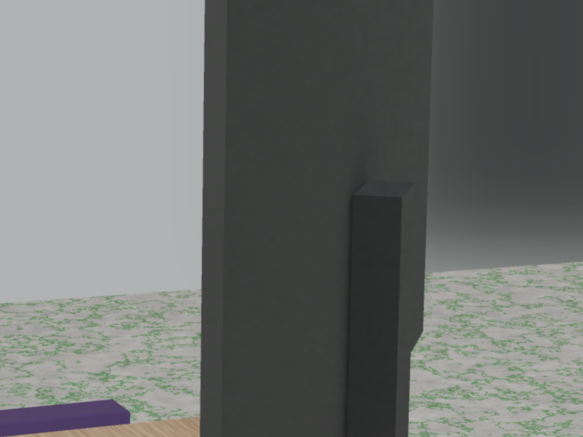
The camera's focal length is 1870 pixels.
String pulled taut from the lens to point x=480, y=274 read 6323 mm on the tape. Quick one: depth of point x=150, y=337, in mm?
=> about 5303 mm
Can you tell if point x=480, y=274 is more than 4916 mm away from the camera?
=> yep
